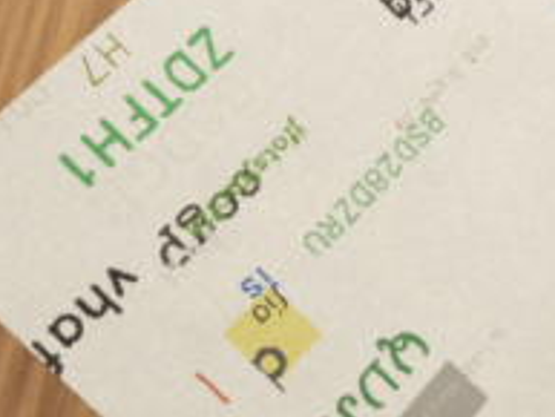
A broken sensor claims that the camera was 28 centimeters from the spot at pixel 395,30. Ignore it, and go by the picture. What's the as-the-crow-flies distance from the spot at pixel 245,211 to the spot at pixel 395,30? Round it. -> 8 centimeters
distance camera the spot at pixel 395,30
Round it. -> 35 centimeters
